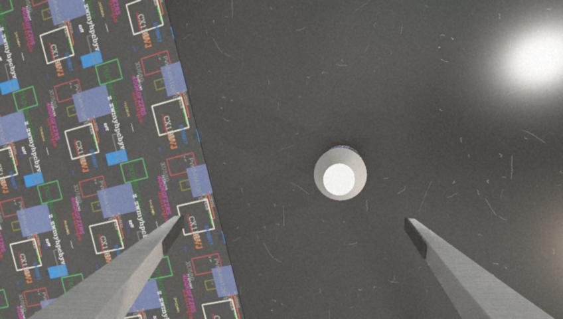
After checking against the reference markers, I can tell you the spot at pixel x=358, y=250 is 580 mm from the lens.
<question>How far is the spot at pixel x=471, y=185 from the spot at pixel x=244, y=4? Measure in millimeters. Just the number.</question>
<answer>448</answer>
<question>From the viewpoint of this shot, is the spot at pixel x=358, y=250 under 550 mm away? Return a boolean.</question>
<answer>False</answer>
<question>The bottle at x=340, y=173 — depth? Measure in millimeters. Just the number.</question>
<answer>395</answer>
